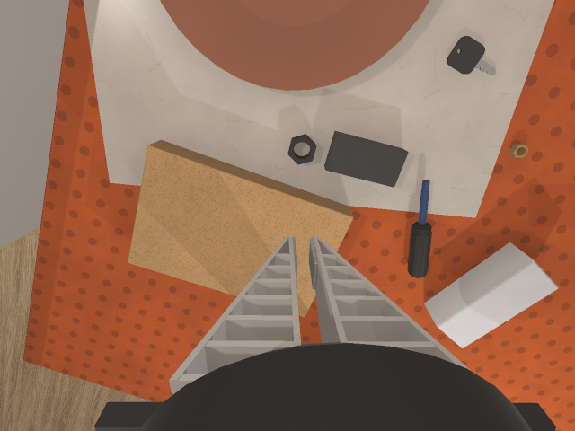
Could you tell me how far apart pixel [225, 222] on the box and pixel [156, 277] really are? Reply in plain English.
Somewhere around 14.2 cm.
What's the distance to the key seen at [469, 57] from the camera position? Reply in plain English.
The key seen at [469, 57] sits about 28 cm away.
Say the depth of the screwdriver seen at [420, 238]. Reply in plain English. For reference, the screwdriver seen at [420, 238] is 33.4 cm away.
It's 33.4 cm.
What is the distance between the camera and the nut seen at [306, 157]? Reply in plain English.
31 cm.
